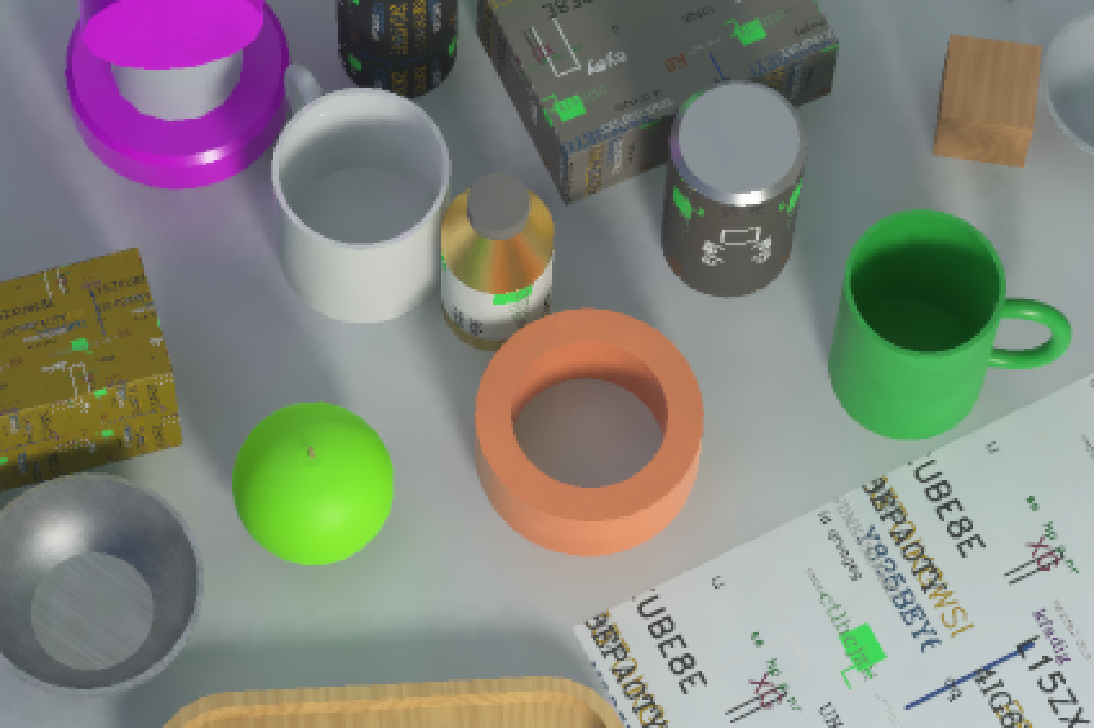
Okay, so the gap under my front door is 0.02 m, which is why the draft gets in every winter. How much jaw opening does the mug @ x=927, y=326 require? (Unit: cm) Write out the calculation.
Distance ≈ 242.3 cm
Edge pixels: (846, 410), (997, 258)
Apparent span = √((997 − 846)² + (410 − 258)²) = 214 px
Focal length ≈ 5000 px
Physical span = distance × apparent span ÷ focal length = 242.3 × 214 ÷ 5000 = 10.4 cm
